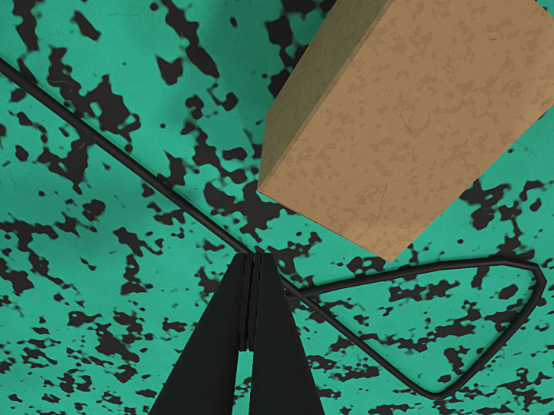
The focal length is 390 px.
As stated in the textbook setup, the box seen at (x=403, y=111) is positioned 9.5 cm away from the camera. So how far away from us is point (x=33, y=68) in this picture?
Around 15.7 cm
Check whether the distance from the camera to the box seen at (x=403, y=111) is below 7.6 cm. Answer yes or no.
No
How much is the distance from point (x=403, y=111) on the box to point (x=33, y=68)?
Around 14.6 cm
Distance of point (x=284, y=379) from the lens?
Around 9 cm
